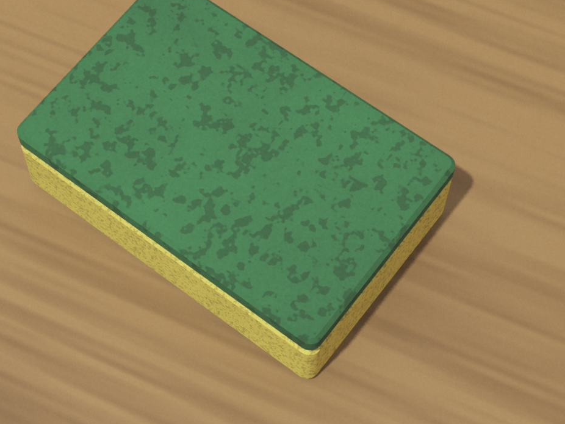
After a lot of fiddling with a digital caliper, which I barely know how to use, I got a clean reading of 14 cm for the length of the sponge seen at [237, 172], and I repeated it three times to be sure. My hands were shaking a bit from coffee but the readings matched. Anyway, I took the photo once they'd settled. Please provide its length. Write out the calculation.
Real size ~ 14.0 cm (from the question)
Answer: 14.0 cm
